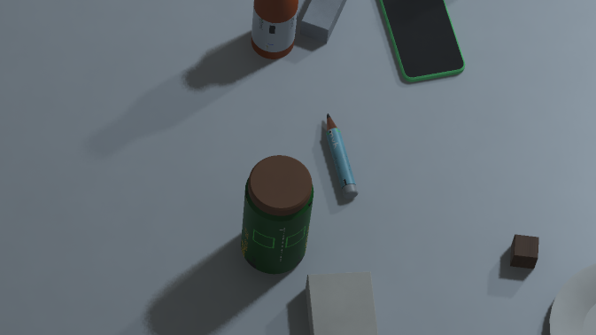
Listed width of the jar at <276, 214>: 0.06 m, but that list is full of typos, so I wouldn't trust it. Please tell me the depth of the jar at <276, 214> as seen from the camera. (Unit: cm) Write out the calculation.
Actual size ≈ 7.0 cm
Opposite edges: (244, 212), (310, 217)
Apparent size = sqrt((310 - 244)^2 + (217 - 212)^2) = 66 px
Focal length ≈ 1990 px
Distance from the camera = focal length * actual size / apparent size = 1990 * 7.0 / 66 = 211.1 cm
